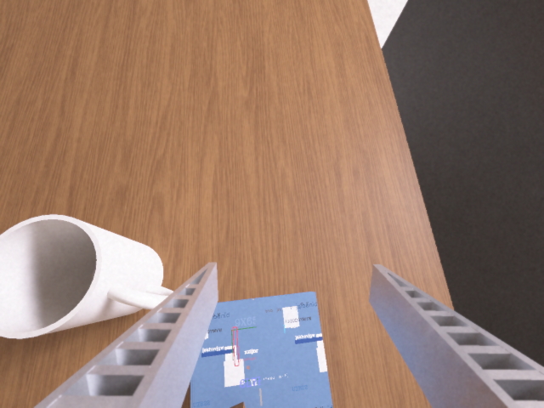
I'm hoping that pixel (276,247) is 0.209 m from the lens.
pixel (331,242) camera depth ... 0.273 m
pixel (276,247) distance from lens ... 0.266 m
